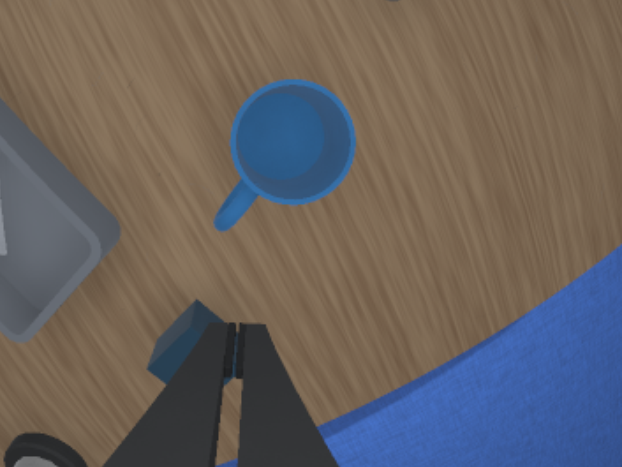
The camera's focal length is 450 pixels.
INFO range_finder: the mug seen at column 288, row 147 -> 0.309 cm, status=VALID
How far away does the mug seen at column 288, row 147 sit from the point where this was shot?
I think there's been a mix-up: it looks like 0.309 meters, not 0.309 cm.

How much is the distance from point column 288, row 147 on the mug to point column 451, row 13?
0.167 meters

